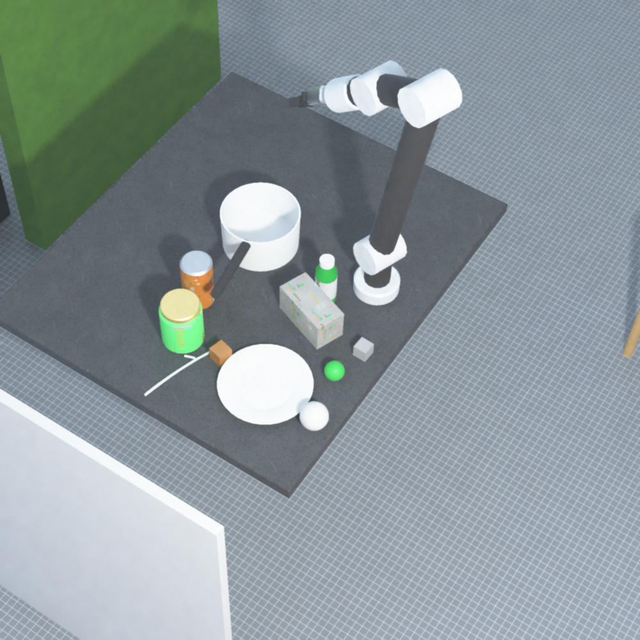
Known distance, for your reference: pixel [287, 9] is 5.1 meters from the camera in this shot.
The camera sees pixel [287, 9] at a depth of 5.1 meters.
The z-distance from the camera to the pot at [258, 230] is 3.16 meters.
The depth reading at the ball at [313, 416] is 2.78 meters.
